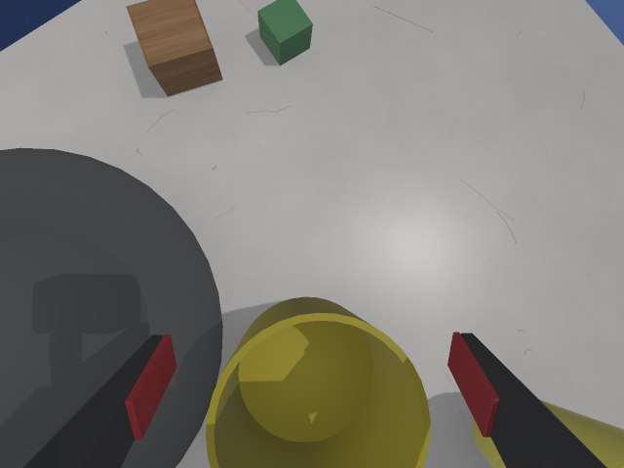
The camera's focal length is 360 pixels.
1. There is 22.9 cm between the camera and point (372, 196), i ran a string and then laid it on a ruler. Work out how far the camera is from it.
22.9 cm.
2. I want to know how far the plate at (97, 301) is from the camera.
20.5 cm.
